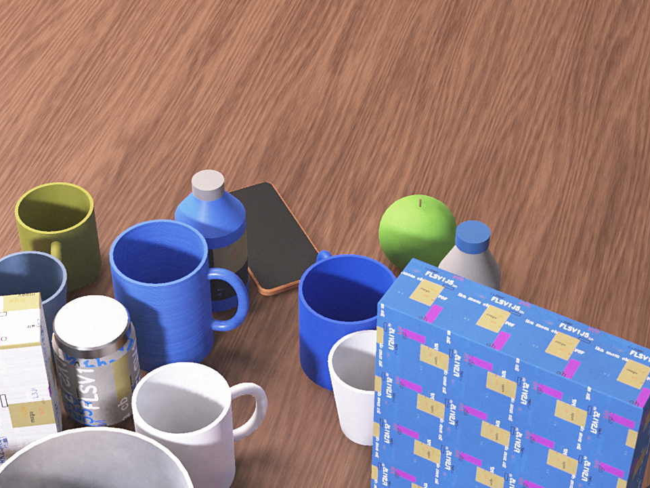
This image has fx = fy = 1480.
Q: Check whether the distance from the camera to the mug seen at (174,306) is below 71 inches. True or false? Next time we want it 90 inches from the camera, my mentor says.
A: true
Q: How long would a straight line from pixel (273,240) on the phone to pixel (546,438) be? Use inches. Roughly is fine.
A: 20 inches
